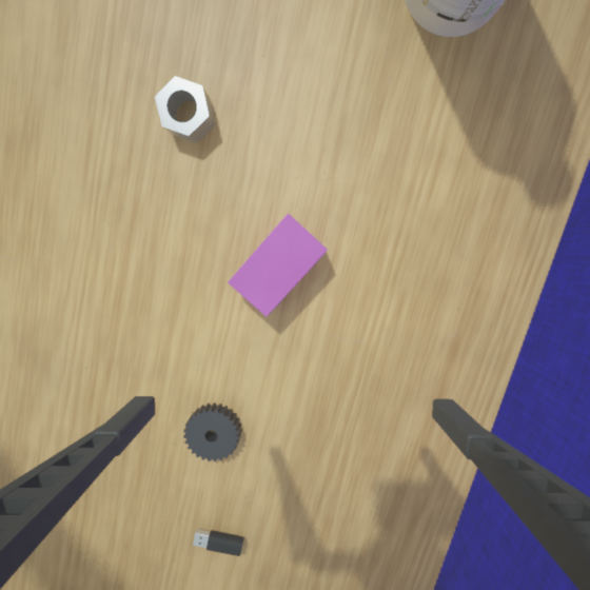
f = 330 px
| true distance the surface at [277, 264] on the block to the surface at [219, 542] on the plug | 23.7 centimetres. |
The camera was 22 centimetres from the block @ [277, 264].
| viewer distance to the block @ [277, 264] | 22 centimetres. |
